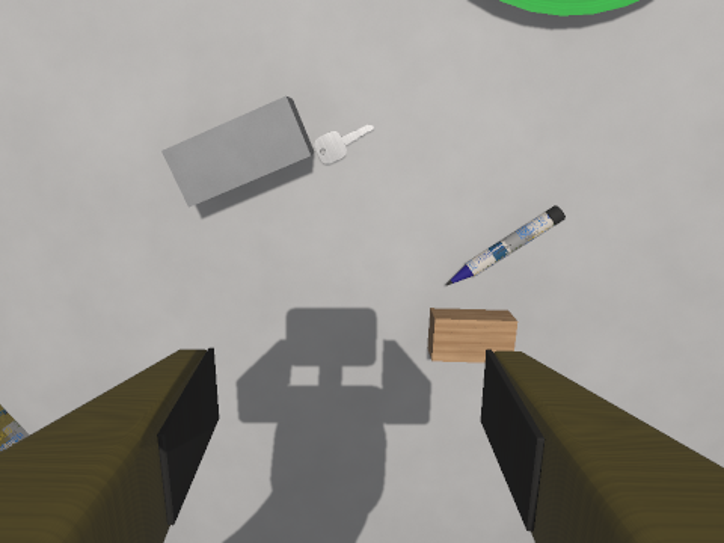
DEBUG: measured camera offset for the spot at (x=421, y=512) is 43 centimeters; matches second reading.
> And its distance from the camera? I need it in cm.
43 centimeters
